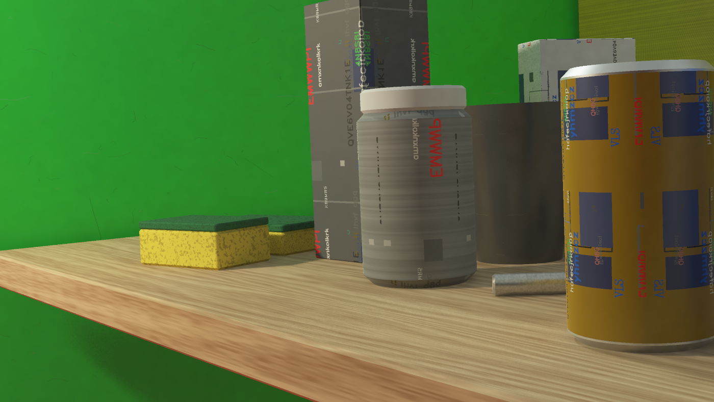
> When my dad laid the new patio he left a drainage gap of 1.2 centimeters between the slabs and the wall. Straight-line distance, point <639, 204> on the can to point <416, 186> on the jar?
About 20.2 centimeters
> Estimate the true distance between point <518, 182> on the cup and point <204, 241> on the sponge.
About 23.8 centimeters
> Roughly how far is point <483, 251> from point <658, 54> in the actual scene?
About 75.2 centimeters
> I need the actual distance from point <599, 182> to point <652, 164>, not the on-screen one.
About 2.3 centimeters
